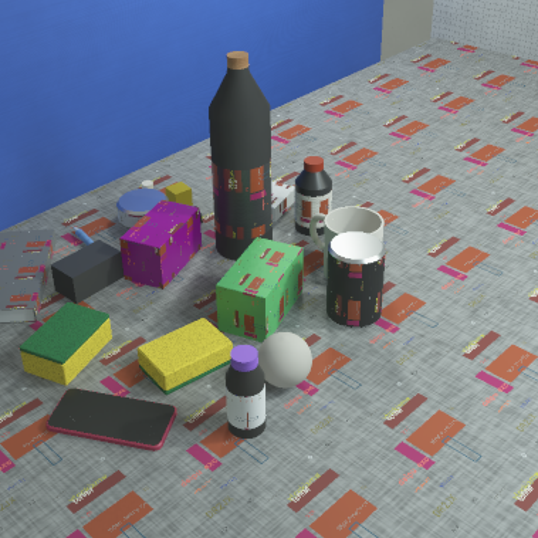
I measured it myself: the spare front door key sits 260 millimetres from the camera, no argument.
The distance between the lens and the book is 1216 millimetres.
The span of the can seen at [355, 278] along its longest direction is 125 millimetres.
